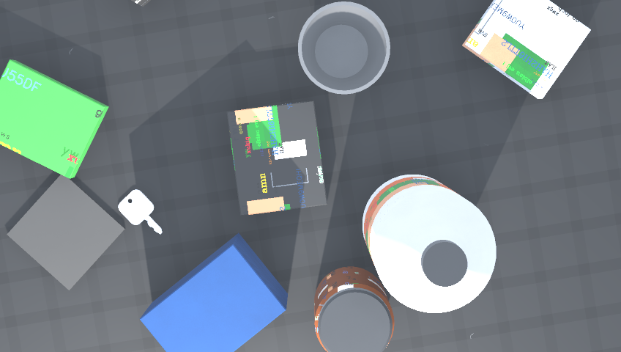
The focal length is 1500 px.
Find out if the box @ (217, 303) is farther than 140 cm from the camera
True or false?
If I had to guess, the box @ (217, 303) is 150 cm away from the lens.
False.

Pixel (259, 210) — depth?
Seen from the camera, pixel (259, 210) lies at a depth of 128.1 cm.

